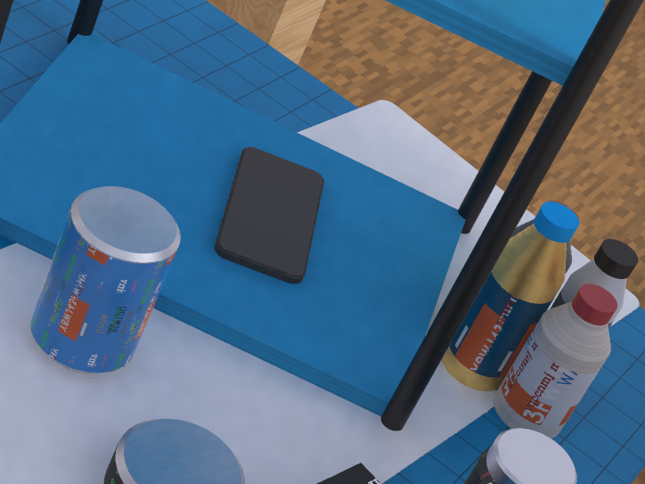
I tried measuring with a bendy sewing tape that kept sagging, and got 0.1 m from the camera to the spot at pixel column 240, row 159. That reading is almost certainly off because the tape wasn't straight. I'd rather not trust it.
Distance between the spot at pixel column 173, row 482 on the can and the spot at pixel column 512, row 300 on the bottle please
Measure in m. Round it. 0.31 m.
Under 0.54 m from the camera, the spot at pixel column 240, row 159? Nope.
